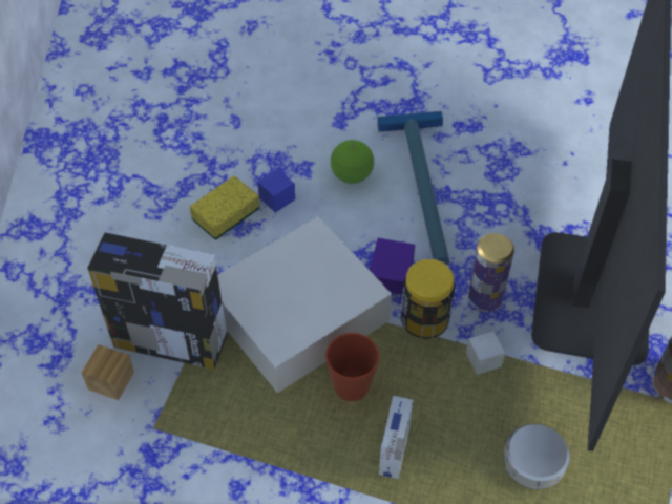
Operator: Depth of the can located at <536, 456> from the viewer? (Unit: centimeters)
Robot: 138
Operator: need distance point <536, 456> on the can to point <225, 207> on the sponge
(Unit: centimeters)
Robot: 62
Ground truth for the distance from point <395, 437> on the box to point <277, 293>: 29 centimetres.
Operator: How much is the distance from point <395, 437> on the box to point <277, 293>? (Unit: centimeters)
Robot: 29
